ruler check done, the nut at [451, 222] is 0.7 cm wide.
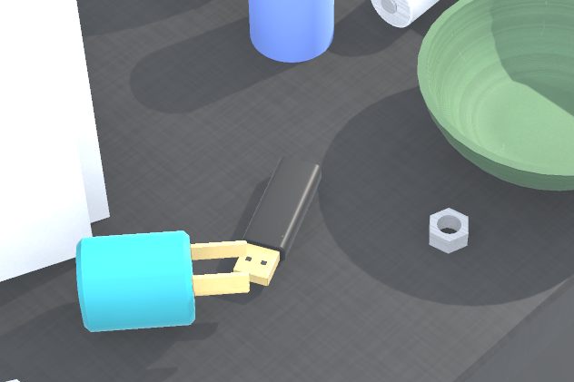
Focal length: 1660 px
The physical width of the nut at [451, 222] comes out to 0.7 cm.
